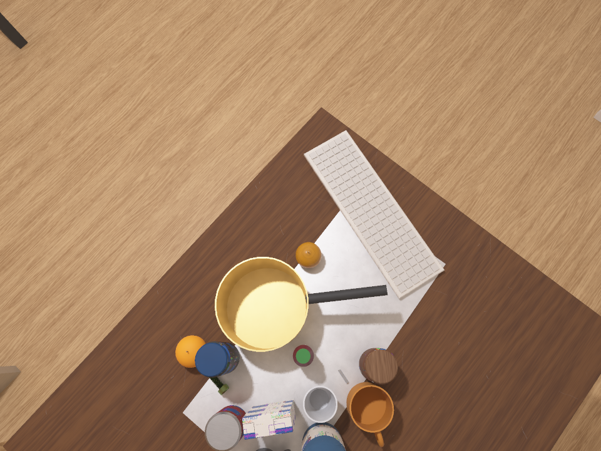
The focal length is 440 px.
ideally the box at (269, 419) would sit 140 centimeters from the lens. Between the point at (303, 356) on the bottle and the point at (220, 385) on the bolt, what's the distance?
Roughly 22.1 centimeters.
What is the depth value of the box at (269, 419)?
Roughly 82 centimeters.
